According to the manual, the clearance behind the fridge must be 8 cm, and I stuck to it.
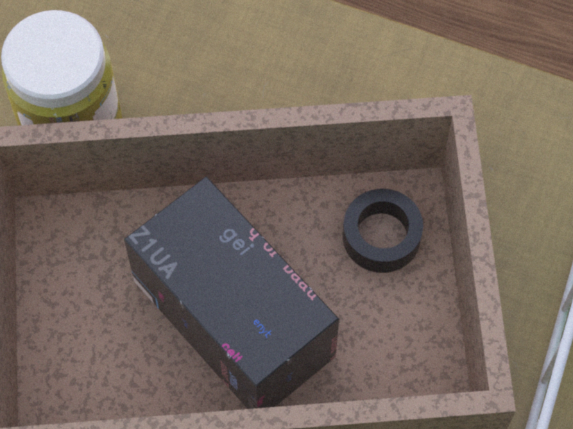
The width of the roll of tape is 5 cm.
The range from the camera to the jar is 92 cm.
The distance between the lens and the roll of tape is 98 cm.
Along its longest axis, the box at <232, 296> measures 13 cm.
